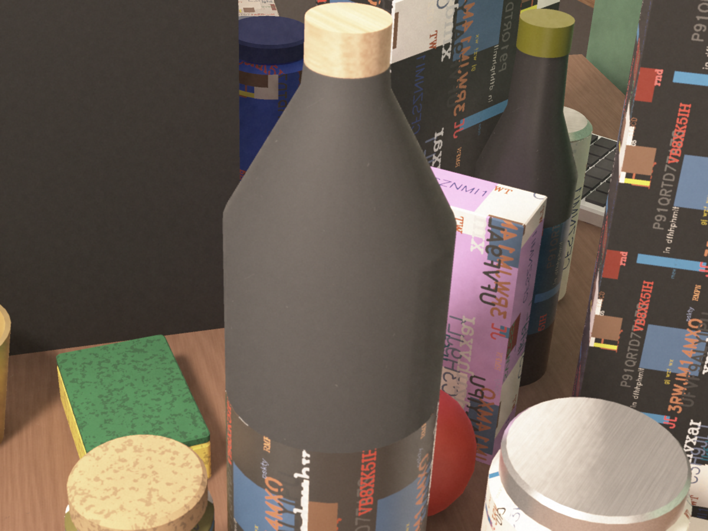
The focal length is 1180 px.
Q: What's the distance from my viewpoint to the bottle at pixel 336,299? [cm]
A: 41
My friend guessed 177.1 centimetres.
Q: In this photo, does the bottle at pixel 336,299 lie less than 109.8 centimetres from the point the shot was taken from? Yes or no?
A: Yes
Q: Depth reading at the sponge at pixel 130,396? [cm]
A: 66.4
